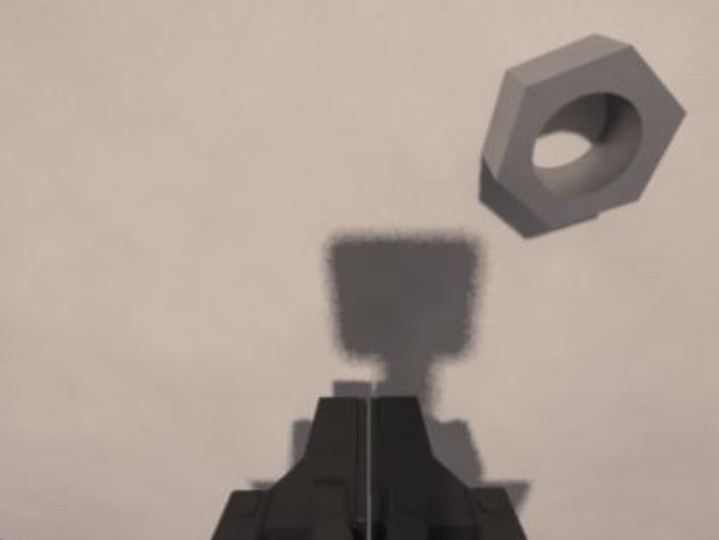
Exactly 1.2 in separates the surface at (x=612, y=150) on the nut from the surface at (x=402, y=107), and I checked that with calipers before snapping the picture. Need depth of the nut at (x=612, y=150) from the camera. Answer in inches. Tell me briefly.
The camera is 2.4 in from the nut at (x=612, y=150).
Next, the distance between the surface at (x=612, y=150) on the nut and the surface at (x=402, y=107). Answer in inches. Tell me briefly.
The answer is 1.2 in.
